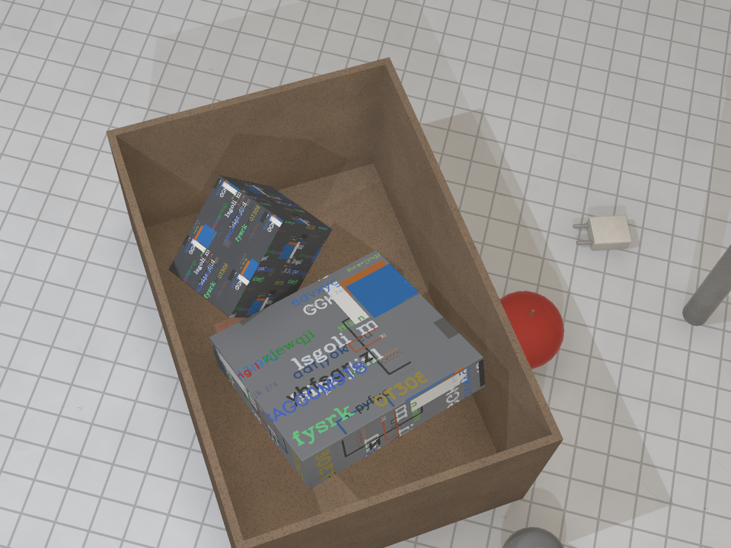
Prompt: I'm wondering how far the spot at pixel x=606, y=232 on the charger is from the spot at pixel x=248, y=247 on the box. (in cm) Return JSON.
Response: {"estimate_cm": 39.5}

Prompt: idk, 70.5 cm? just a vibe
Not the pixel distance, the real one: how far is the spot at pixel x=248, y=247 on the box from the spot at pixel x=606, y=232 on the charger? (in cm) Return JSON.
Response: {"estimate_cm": 39.5}

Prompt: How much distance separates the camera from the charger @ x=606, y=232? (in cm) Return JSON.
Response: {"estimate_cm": 111.9}

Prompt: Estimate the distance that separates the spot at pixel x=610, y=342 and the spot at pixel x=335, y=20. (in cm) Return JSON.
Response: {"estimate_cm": 46.7}

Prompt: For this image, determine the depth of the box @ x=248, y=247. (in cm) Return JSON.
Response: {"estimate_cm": 91.3}

